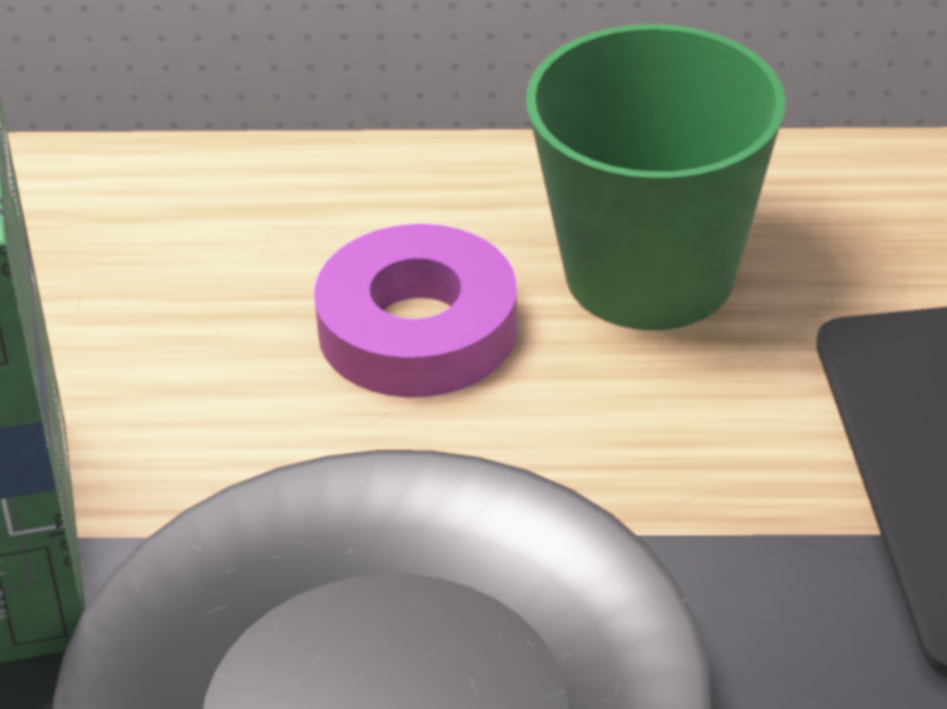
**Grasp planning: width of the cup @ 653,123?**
0.079 m

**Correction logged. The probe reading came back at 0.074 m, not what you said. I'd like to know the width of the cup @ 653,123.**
0.074 m

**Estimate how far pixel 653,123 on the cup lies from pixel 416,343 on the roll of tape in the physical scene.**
0.118 m

